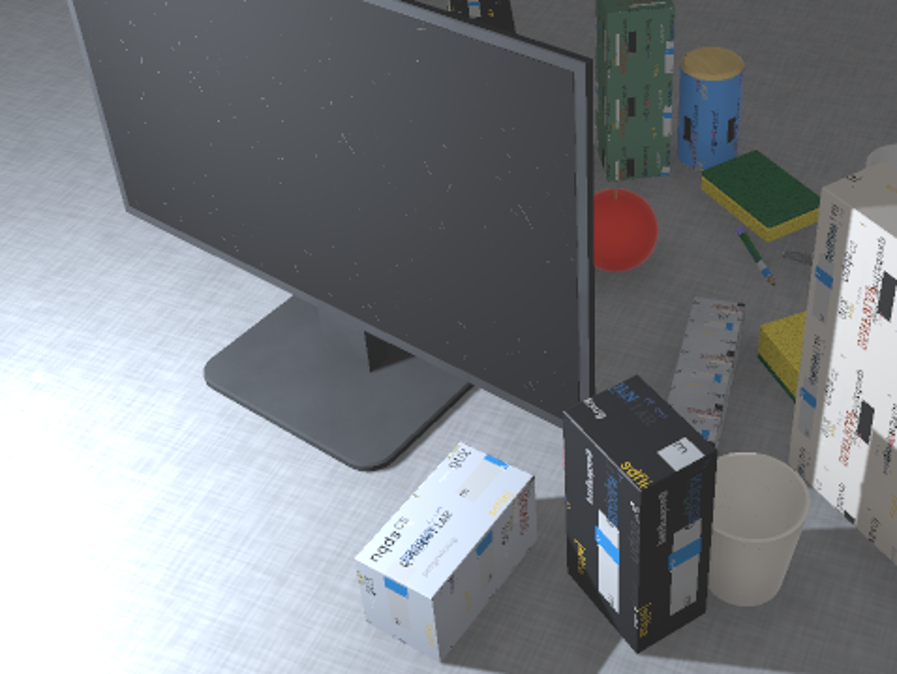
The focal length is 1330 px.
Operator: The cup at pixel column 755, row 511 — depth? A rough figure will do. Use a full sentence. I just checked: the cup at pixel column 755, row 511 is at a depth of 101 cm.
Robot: The z-distance from the camera to the cup at pixel column 755, row 511 is 101 cm.
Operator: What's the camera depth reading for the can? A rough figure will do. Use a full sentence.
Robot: The range from the camera to the can is 137 cm.
